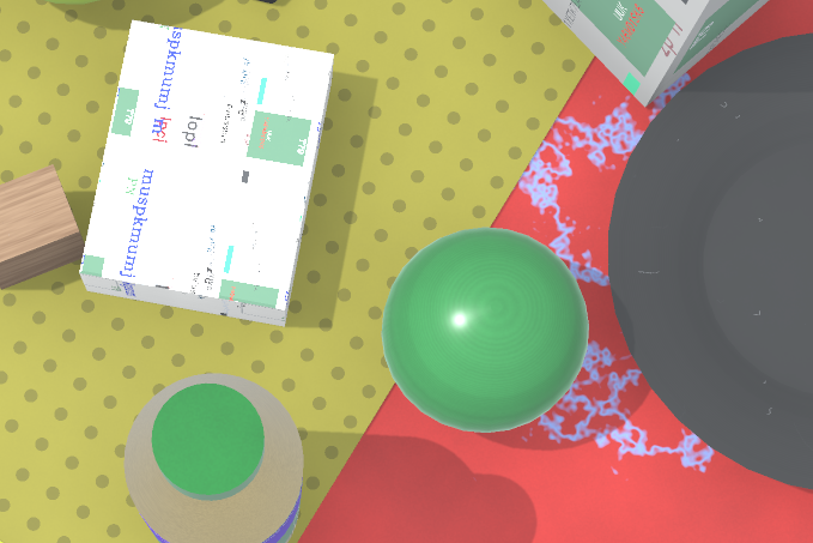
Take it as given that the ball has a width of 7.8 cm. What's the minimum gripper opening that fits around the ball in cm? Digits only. 7.8
